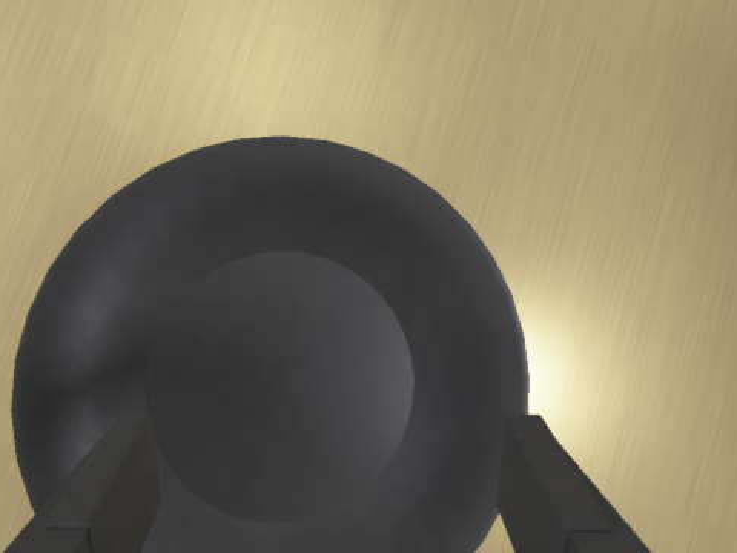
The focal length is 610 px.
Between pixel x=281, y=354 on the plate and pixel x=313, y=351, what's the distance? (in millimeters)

The distance is about 11 mm.

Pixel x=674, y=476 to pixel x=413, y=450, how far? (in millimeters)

Approximately 107 mm.

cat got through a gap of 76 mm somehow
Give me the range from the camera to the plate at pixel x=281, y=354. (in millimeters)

The camera is 202 mm from the plate at pixel x=281, y=354.

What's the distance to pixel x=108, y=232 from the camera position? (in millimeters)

Roughly 177 mm.

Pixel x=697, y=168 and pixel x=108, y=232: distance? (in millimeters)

Approximately 220 mm.

